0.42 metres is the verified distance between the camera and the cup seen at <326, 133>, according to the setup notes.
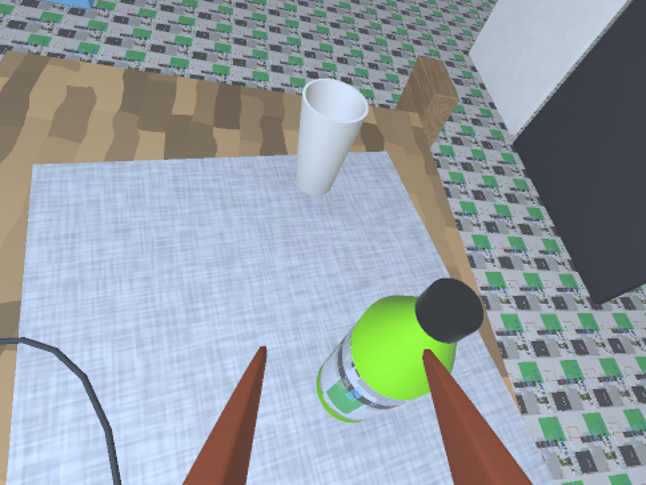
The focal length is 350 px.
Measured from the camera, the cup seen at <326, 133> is 0.42 metres away.
